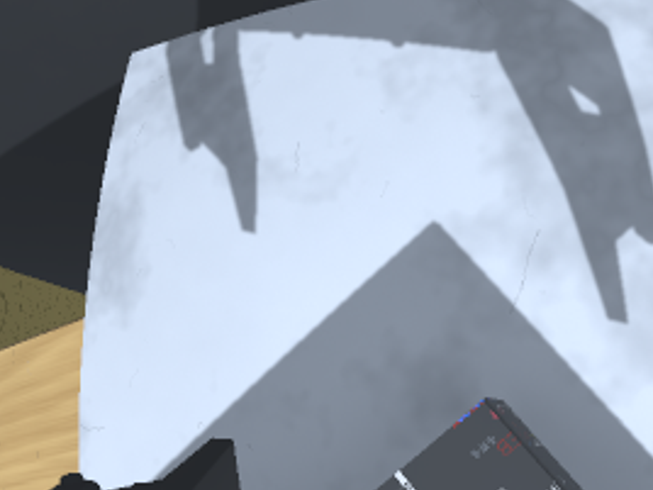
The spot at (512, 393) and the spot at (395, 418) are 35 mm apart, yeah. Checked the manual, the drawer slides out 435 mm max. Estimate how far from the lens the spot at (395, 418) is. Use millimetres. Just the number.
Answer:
164
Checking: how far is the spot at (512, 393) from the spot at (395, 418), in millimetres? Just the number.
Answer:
35
